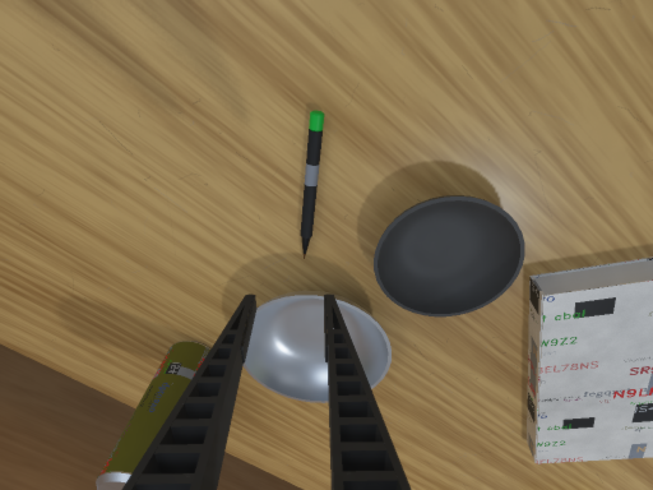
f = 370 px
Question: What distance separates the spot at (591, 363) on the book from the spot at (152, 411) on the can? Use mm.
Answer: 371 millimeters.

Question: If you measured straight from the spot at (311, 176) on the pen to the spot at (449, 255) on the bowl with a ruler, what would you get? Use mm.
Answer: 126 millimeters.

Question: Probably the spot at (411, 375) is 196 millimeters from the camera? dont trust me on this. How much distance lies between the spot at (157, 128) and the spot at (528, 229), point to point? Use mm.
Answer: 282 millimeters.

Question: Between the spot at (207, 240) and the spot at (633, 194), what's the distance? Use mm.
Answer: 320 millimeters.

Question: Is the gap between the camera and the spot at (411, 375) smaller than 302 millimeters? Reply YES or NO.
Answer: NO.

